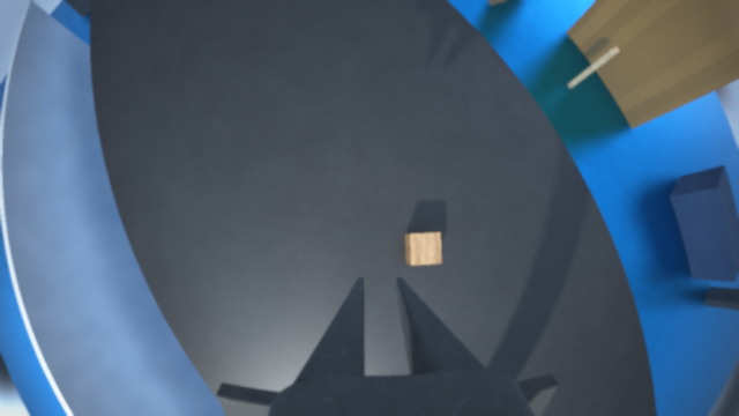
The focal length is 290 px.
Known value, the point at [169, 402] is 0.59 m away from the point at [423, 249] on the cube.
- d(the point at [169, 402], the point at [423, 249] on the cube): 0.59 m
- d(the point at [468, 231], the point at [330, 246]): 0.193 m
